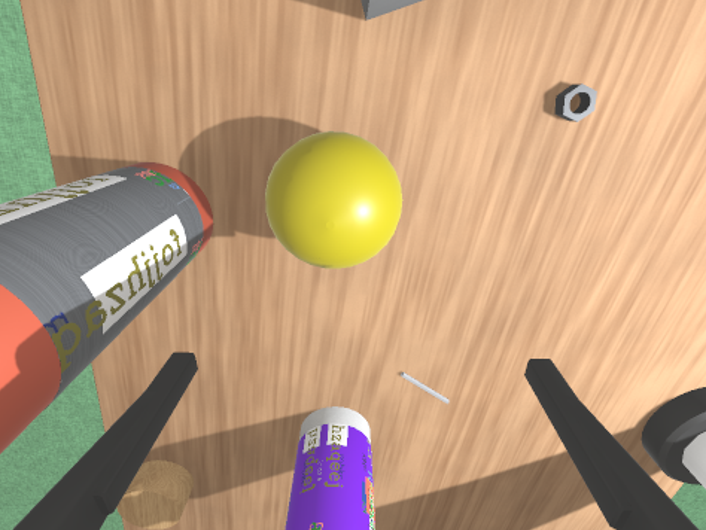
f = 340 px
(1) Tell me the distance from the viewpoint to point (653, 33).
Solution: Depth: 15.8 cm.
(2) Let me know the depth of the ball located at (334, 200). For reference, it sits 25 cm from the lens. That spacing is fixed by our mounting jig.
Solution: The stated value is 25 cm.
